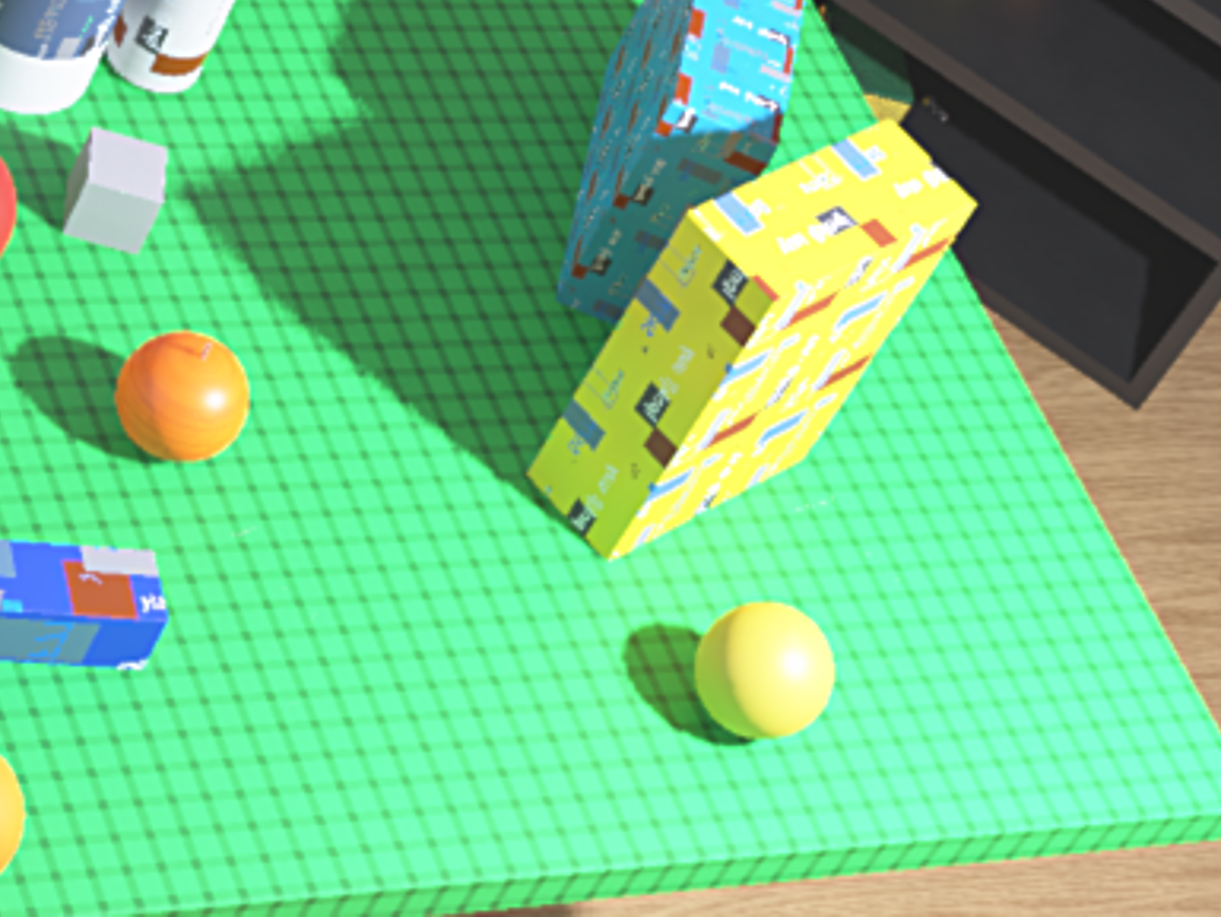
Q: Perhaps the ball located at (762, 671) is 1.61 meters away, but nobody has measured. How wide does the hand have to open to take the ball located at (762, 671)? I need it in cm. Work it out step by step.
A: Distance from the camera: about 209.4 cm
Opposite edges: (696, 671), (829, 671)
Apparent span = 829 - 696 = 133 px
Focal length: about 4320 px
Real span = distance from the camera * apparent span / focal length = 209.4 * 133 / 4320 = 6.4 cm
